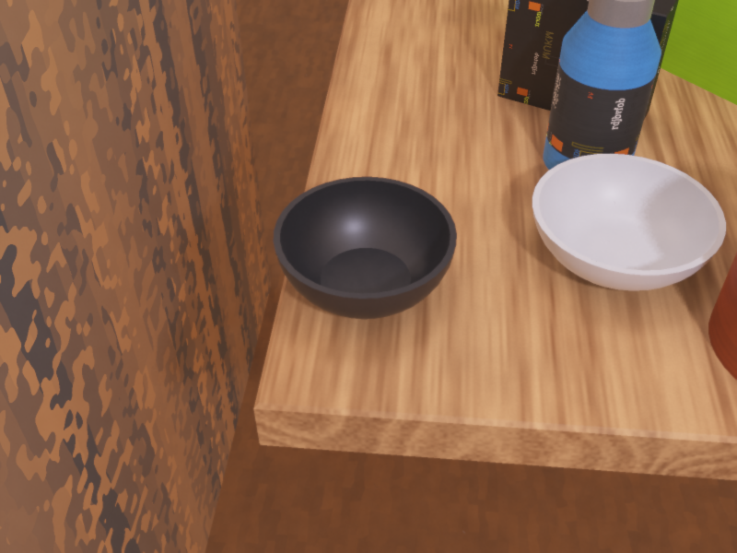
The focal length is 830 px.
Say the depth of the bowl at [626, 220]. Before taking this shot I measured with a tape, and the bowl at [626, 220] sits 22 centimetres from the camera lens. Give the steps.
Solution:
Depth = 22.0 cm (from the question)
No estimate is needed, so the answer is 22.0 cm.
